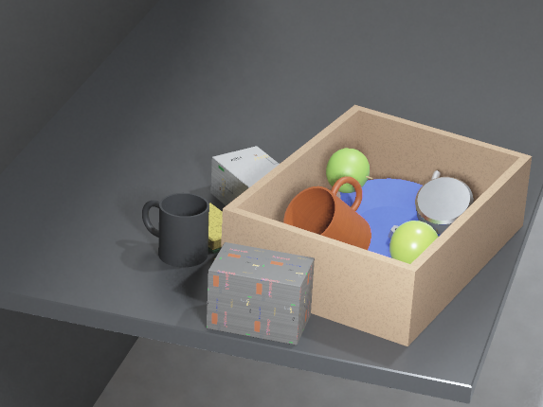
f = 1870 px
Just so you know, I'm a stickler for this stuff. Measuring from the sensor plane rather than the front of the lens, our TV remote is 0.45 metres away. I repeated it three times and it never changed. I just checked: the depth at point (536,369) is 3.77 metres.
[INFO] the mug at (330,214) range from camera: 2.7 metres
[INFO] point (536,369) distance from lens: 3.77 metres
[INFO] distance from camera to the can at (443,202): 2.72 metres
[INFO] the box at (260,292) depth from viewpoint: 2.51 metres
